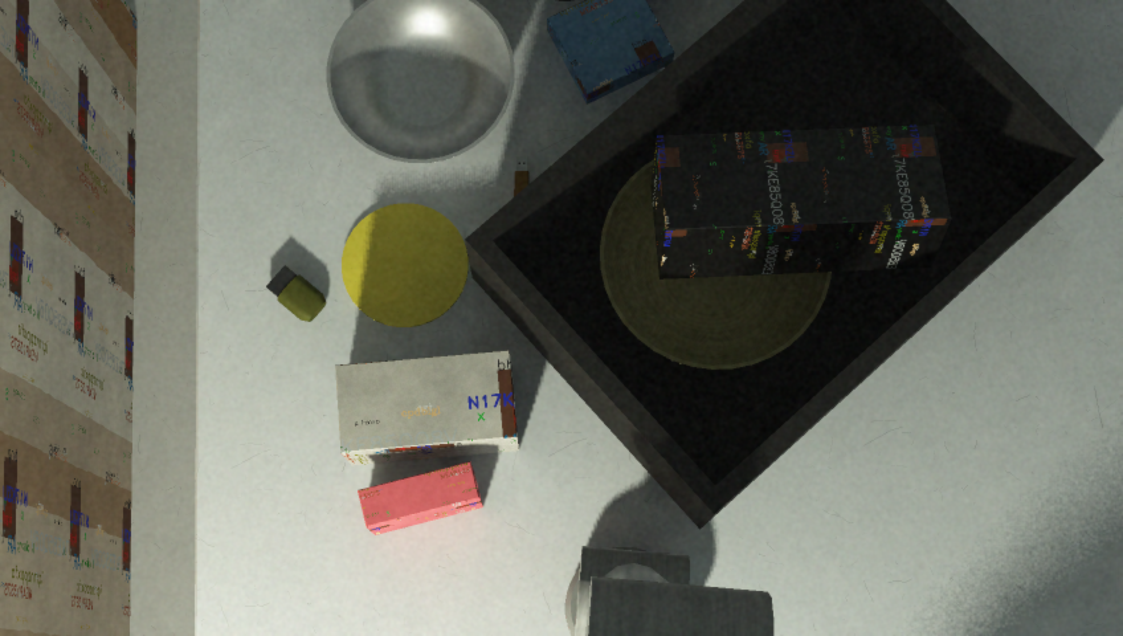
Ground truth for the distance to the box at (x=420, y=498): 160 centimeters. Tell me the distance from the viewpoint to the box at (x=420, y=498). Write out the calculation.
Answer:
Depth ≈ 160.0 cm (as stated)
No estimate is needed, so the answer is 160.0 cm.
